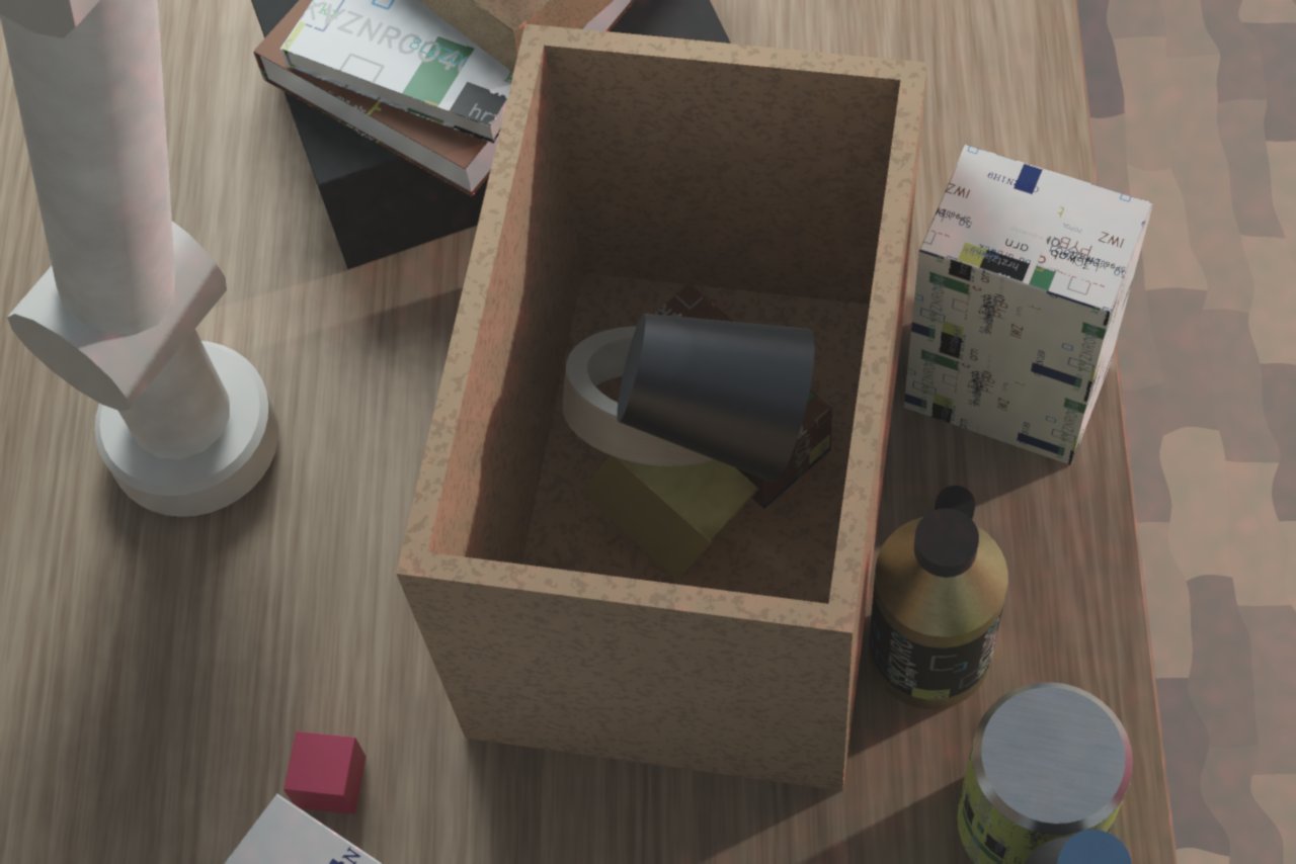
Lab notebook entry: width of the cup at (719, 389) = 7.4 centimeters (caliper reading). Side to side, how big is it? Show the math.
True size ≈ 7.4 cm (from the question)
So the width is 7.4 cm.
